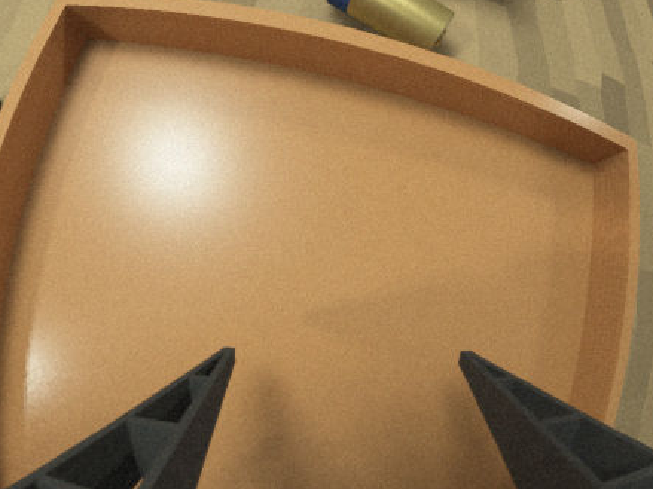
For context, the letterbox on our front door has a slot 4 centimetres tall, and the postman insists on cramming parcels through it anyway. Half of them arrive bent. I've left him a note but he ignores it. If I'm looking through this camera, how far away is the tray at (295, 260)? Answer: The depth is 14 centimetres.
